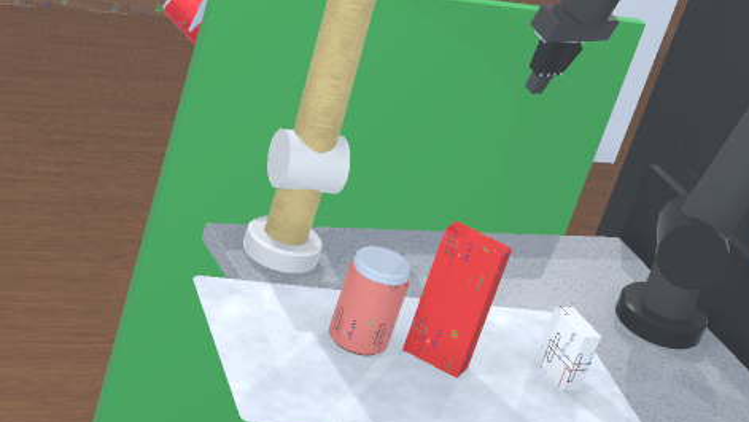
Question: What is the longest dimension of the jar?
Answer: It comes to about 0.14 meters.

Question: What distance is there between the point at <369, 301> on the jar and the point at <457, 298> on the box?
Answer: Straight line: 0.11 meters.

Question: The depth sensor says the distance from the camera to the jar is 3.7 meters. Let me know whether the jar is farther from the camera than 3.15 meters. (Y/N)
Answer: Y.

